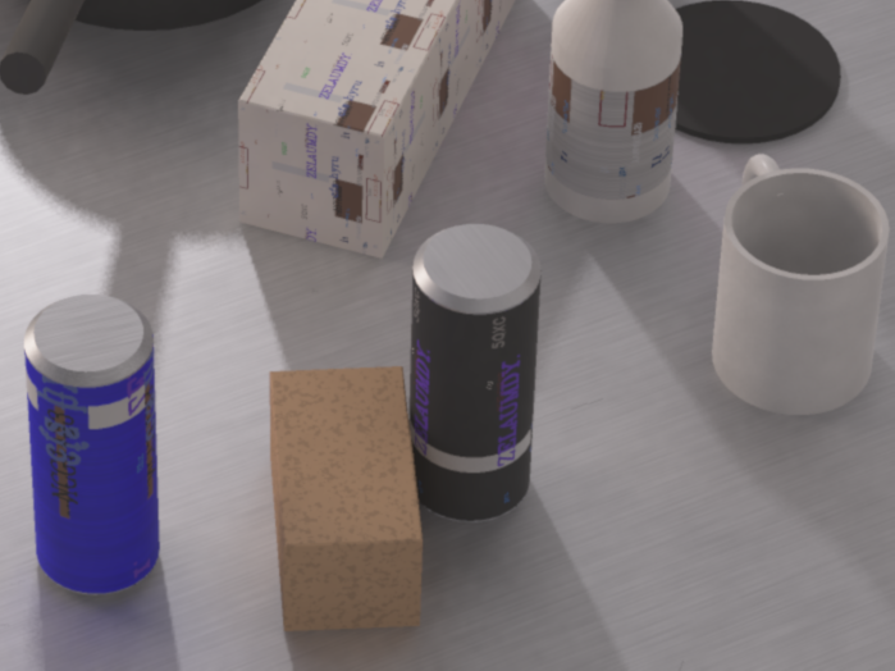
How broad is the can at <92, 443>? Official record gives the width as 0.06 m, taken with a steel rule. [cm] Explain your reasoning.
Physical size = 6.0 cm (your figure)
So the width is 6.0 cm.
